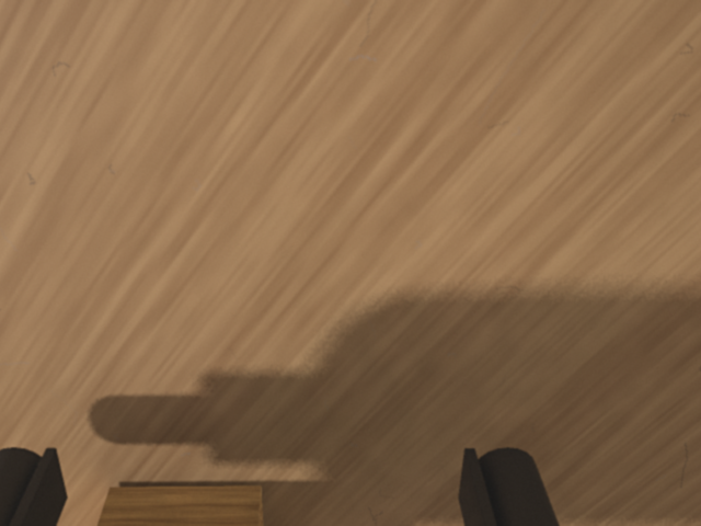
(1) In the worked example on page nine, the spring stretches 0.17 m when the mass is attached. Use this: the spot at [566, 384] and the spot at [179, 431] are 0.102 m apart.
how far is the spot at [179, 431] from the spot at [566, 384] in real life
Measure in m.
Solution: 0.102
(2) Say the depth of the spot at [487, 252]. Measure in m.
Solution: 0.166
